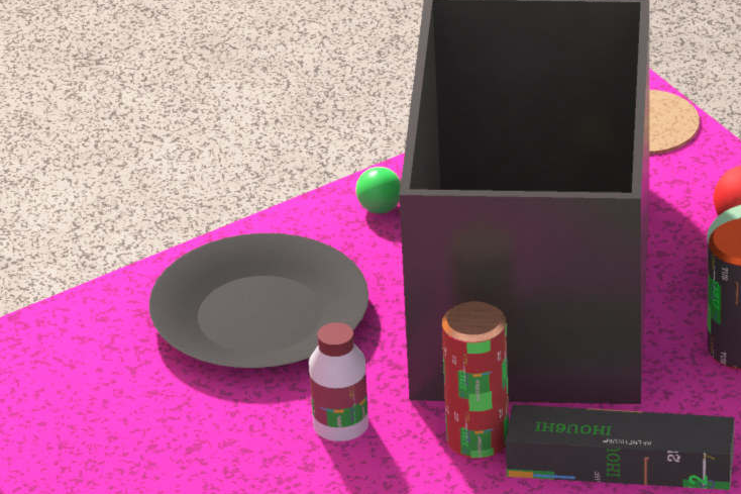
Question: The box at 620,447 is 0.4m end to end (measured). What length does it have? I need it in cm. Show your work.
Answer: Actual span = 40.0 cm, as given
So the length is 40.0 cm.
